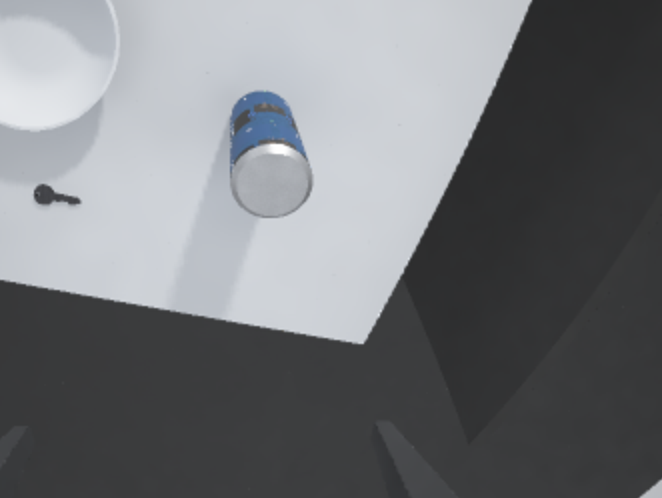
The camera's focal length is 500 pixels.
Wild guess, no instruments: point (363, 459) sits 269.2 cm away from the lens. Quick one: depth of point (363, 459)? Around 234.6 cm.
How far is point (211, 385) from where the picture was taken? Around 187.6 cm.
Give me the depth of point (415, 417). Around 220.2 cm.
